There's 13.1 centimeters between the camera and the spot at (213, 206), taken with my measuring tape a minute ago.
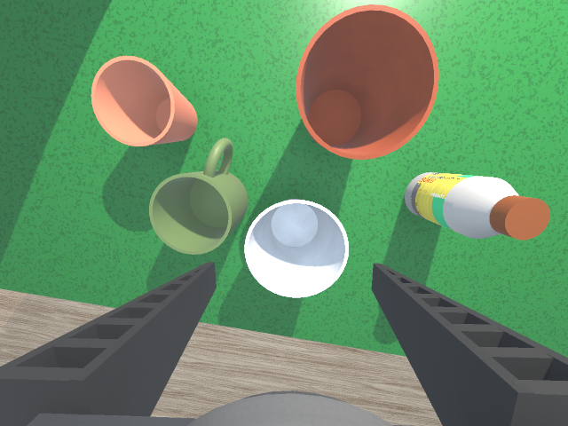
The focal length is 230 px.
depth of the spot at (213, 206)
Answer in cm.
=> 13.1 centimeters
